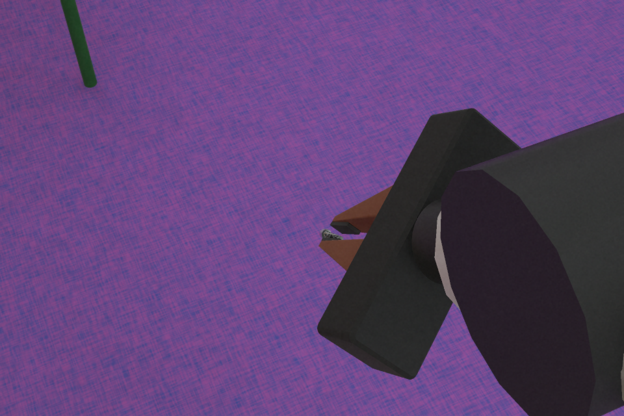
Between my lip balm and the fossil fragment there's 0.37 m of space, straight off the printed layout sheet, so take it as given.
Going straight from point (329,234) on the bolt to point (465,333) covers 1.08 m.
